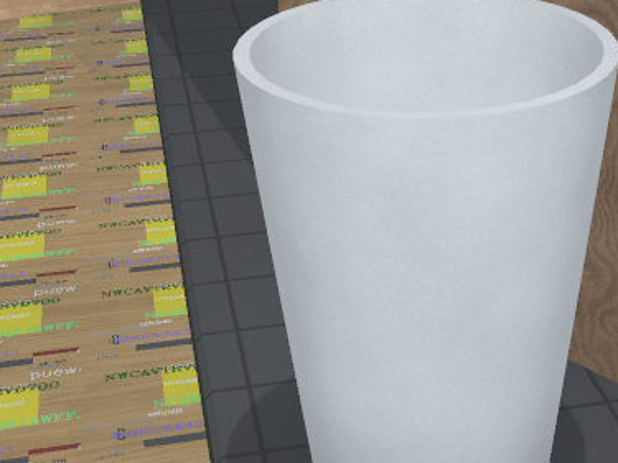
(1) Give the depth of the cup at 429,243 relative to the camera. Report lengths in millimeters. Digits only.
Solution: 242
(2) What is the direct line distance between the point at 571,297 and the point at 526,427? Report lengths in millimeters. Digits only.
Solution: 29
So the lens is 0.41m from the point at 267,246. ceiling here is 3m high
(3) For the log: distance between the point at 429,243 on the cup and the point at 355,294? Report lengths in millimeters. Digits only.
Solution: 19
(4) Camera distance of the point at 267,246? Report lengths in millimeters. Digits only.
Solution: 410
